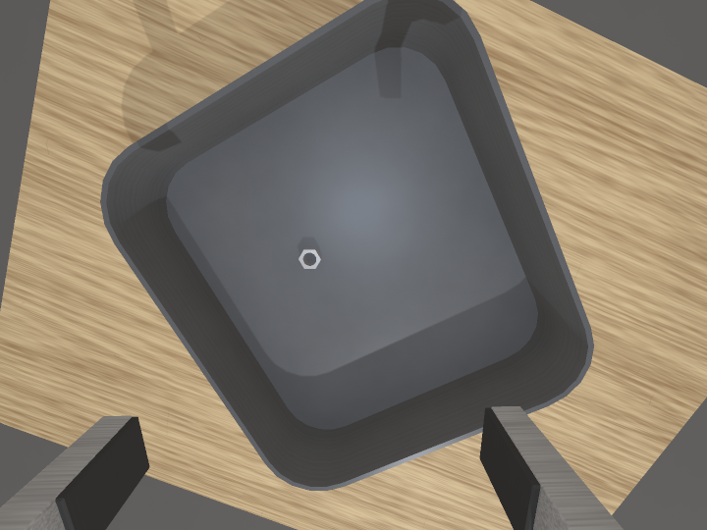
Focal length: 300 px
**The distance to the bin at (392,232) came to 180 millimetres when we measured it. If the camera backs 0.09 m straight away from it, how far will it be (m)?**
0.27

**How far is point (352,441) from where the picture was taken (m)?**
0.195

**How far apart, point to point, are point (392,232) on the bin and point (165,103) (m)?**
0.147

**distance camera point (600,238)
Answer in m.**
0.18

